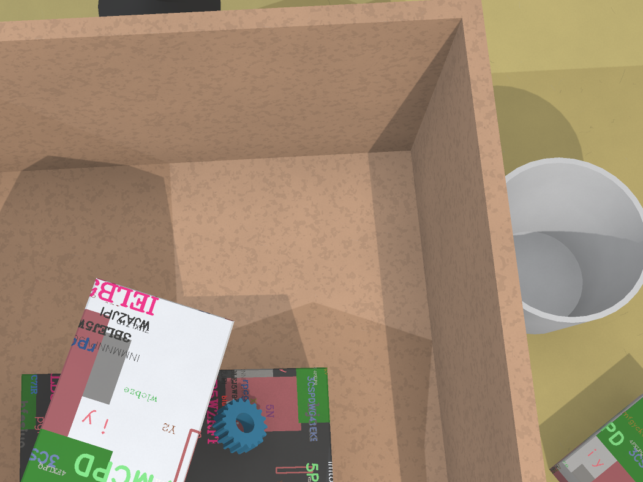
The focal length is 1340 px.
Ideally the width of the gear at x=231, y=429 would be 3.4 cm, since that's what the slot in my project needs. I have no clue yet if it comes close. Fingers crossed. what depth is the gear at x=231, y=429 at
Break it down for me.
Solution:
True size ≈ 2.7 cm
Edges: (217, 441), (261, 411)
Apparent size = sqrt((261 - 217)^2 + (441 - 411)^2) = 53 px
Distance from the camera = focal length * true size / apparent size = 1340 * 2.7 / 53 = 68.3 cm
